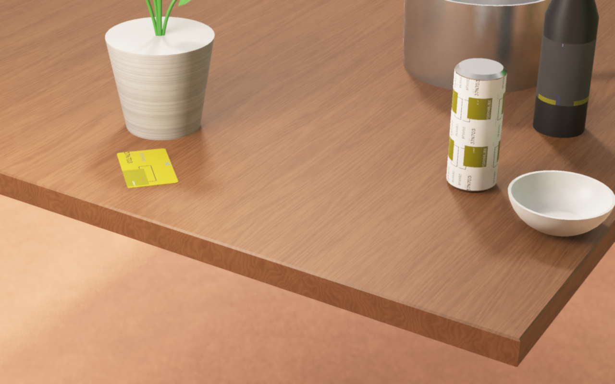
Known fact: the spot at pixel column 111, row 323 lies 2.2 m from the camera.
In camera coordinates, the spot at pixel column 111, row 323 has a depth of 2.2 m.
